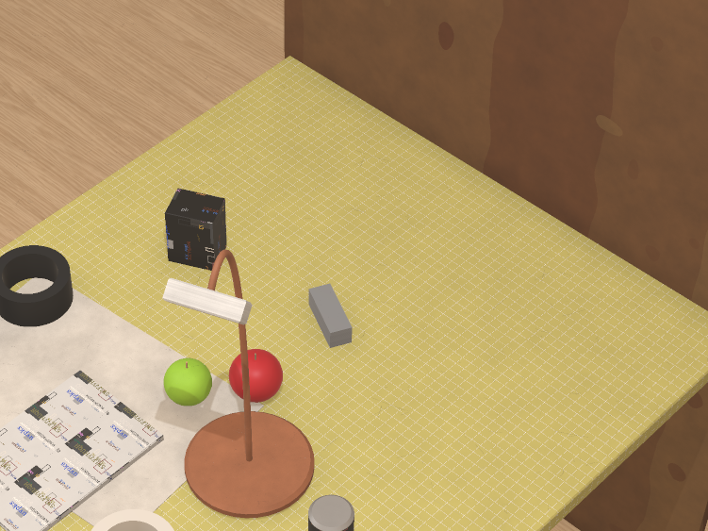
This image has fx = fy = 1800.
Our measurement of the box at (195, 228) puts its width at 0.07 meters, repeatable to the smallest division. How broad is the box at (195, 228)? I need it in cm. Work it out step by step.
True size: about 7.0 cm (as stated)
No estimate is needed, so the answer is 7.0 cm.
